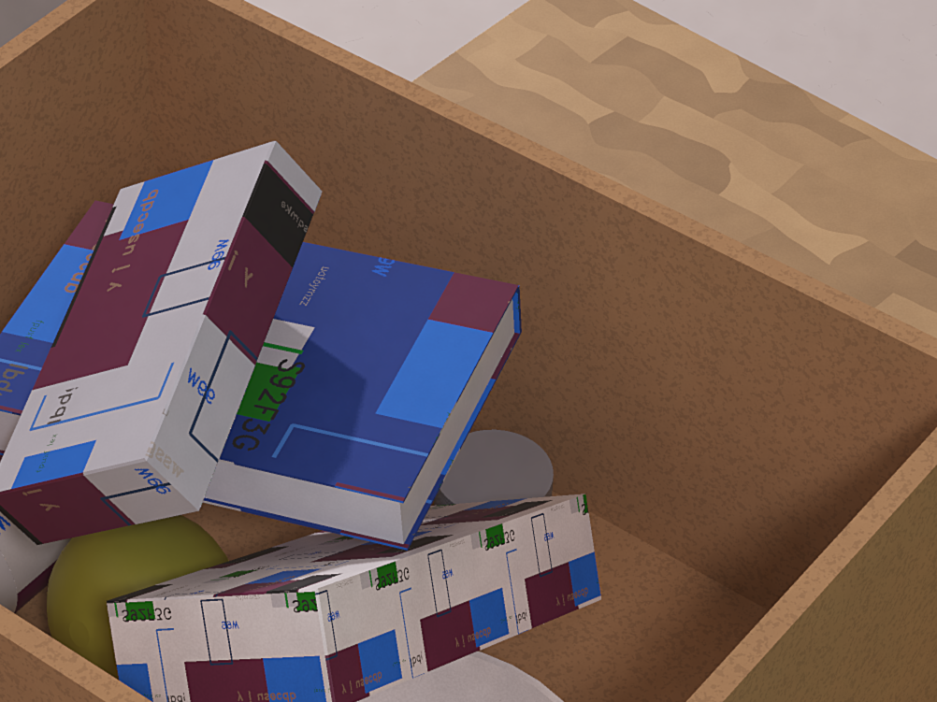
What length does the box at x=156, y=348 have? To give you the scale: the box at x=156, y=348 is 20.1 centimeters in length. The span of the box at x=156, y=348 along its longest direction is 20.1 centimeters.
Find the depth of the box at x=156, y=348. The box at x=156, y=348 has a depth from the camera of 130.9 centimeters.
